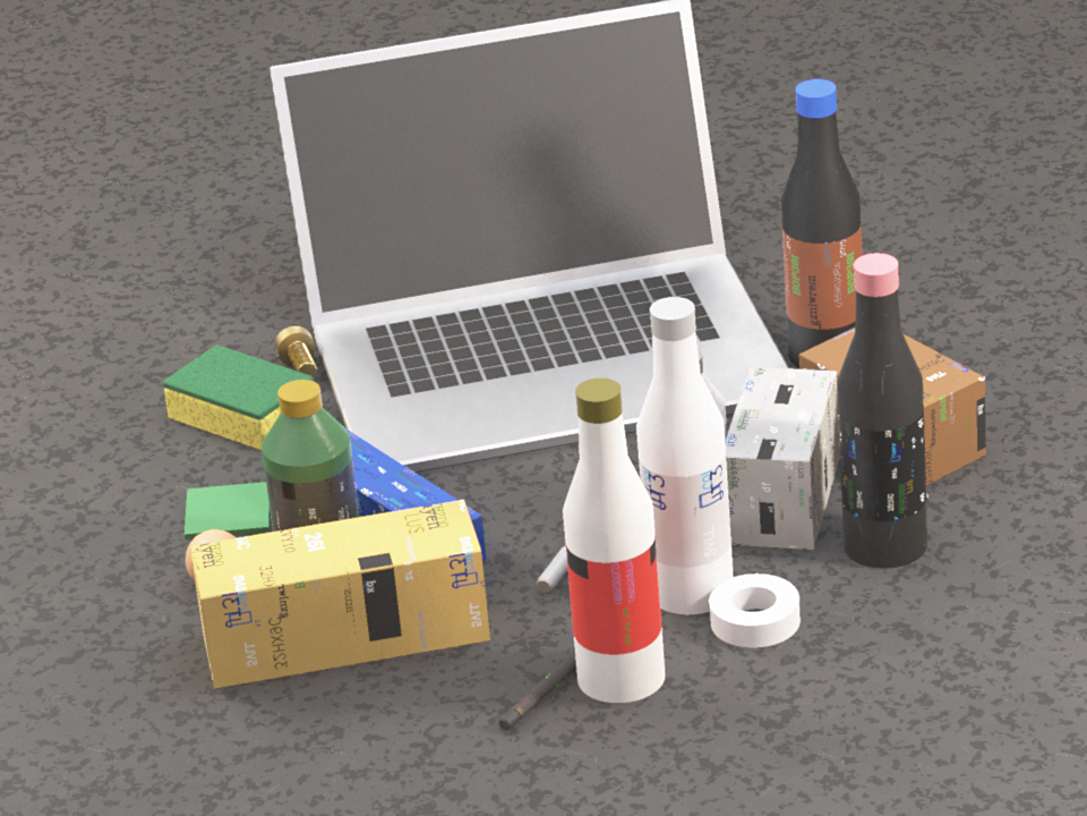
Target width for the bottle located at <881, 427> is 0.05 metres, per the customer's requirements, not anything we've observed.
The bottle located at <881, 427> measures 0.06 metres across.
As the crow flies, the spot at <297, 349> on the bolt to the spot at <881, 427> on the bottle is 0.55 metres.
